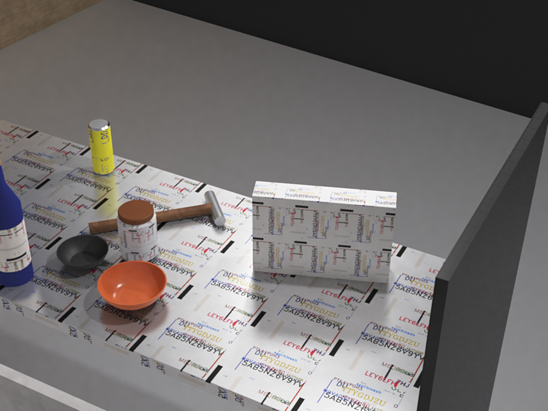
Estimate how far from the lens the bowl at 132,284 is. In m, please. Around 1.96 metres
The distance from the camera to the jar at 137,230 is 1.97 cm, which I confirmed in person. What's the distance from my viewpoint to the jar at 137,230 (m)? It looks closer to 1.97 metres, so I'd double-check that 1.97 cm.
